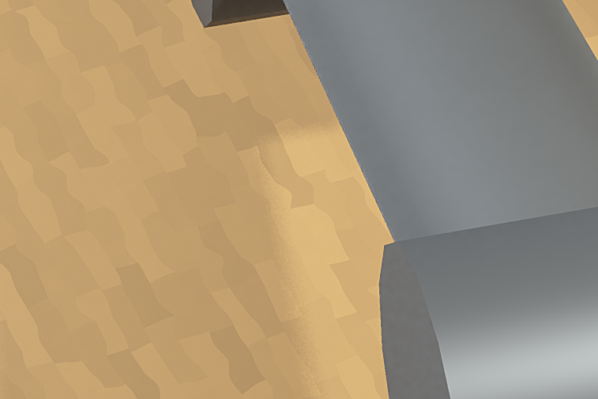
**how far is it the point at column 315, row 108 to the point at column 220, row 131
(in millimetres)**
39

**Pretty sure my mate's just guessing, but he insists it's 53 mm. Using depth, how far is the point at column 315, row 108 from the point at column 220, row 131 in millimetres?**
39

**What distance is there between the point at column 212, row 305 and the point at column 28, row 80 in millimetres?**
138

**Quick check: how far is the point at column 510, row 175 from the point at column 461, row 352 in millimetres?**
91

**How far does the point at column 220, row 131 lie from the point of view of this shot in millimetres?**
1495

